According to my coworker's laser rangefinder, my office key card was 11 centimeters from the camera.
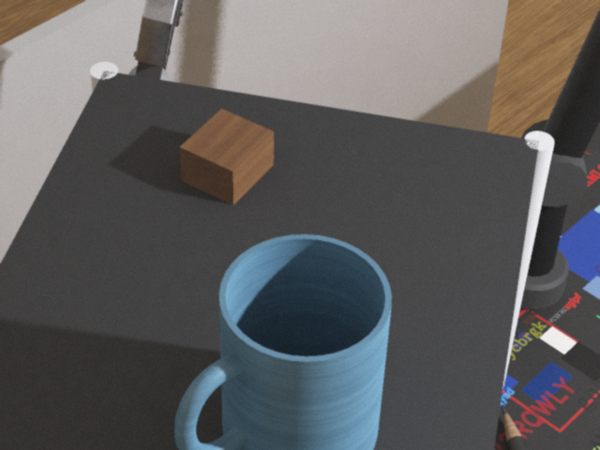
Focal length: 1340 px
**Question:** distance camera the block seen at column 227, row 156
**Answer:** The block seen at column 227, row 156 sits 80.5 centimeters from the camera.

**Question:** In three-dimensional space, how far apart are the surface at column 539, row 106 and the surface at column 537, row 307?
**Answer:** The Euclidean distance from the surface at column 539, row 106 to the surface at column 537, row 307 measures 180.2 centimeters.

